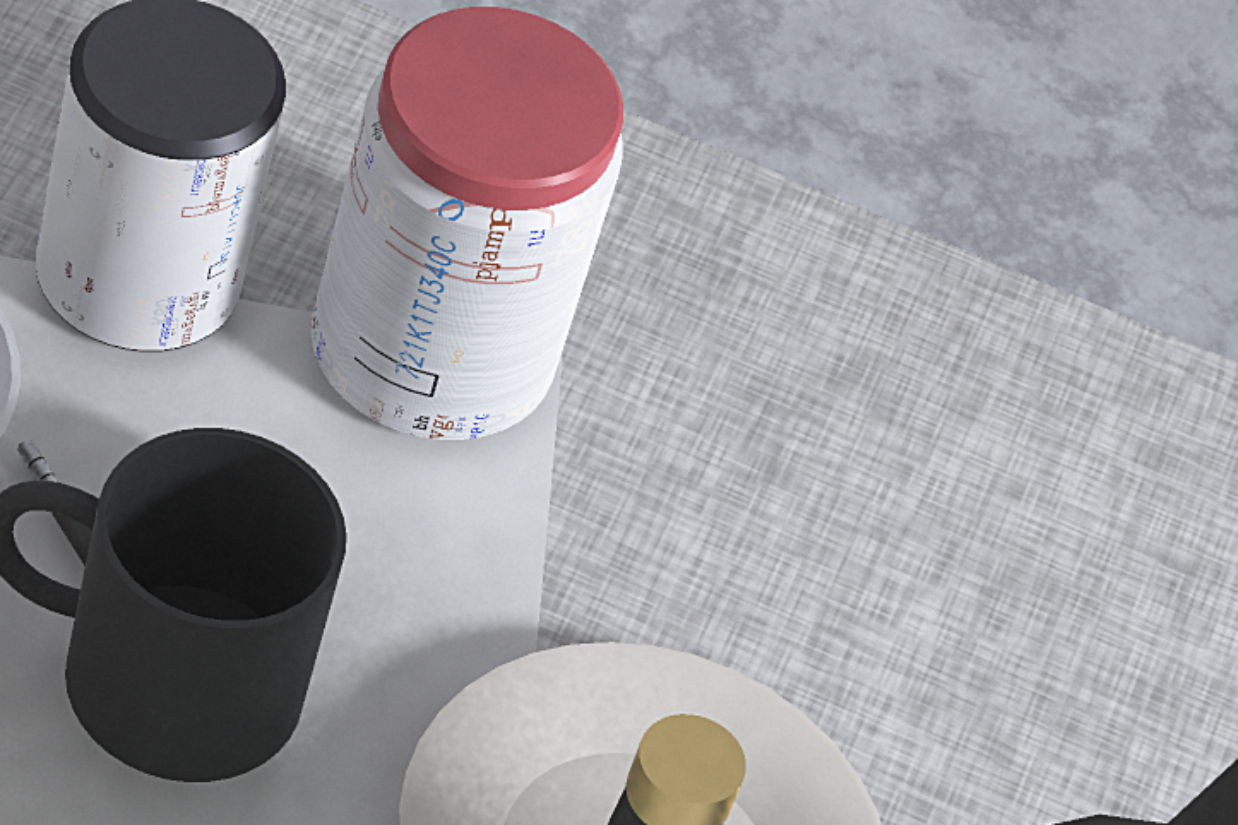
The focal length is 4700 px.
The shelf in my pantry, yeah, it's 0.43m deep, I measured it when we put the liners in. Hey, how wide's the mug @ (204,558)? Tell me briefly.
Around 0.09m across.

